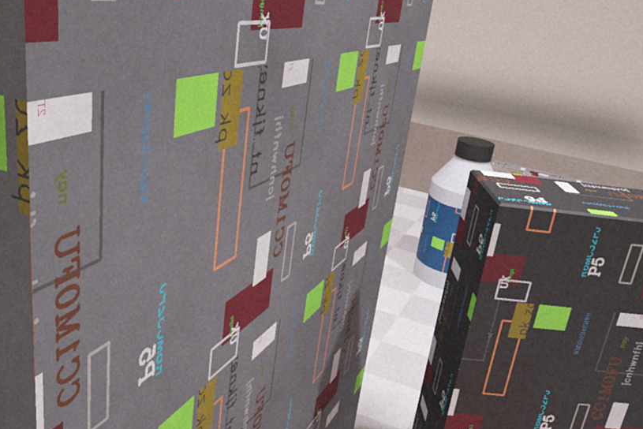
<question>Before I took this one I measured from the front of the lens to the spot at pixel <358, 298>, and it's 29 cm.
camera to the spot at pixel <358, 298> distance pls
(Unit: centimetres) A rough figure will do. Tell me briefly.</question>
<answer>It's 29 cm away.</answer>
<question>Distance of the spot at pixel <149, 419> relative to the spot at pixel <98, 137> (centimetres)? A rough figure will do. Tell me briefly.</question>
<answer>It comes to 7 cm.</answer>
